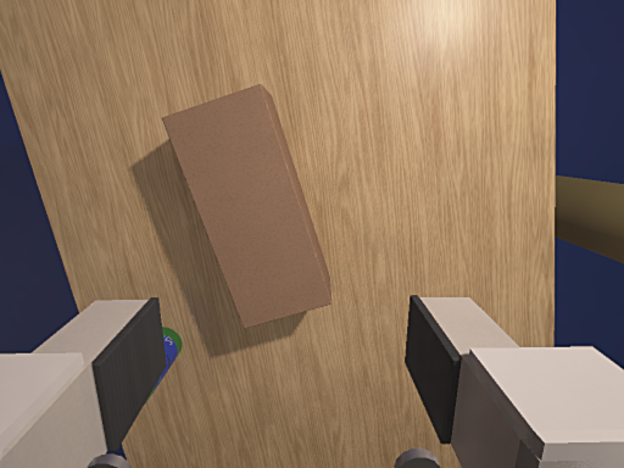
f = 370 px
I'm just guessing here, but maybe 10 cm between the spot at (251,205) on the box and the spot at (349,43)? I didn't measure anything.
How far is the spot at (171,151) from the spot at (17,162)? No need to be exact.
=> 93 cm
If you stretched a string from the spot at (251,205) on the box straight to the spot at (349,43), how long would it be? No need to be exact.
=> 18 cm
